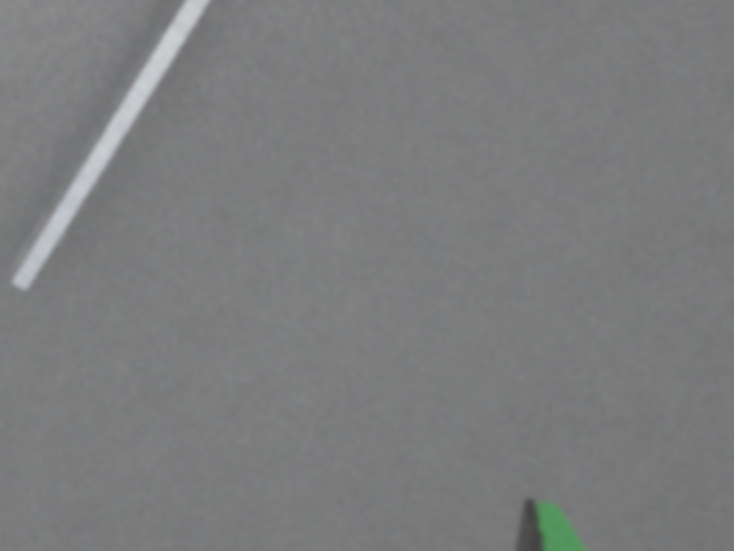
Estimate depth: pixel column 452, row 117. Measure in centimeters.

22.5

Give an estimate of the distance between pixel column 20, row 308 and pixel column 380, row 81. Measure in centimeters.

8.3

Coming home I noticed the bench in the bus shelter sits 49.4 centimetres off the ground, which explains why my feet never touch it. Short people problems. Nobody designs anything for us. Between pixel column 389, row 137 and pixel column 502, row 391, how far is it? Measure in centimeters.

6.1

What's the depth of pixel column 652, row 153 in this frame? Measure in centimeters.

22.9

